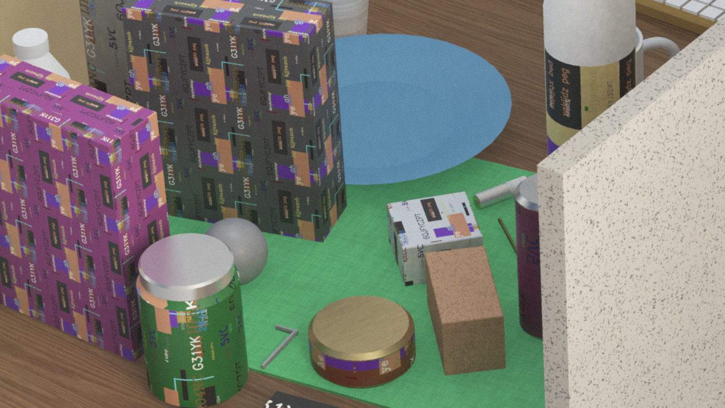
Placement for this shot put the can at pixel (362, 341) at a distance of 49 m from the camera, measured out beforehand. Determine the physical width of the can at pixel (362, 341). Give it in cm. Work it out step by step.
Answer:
49 m can't be right, so I'll go by the picture.
Depth: about 264.1 cm
Opposite edges: (308, 345), (415, 338)
Size in the image = sqrt((415 - 308)^2 + (345 - 338)^2) = 107 px
Focal length: about 3330 px
Actual size = depth * size in the image / focal length = 264.1 * 107 / 3330 = 8.5 cm
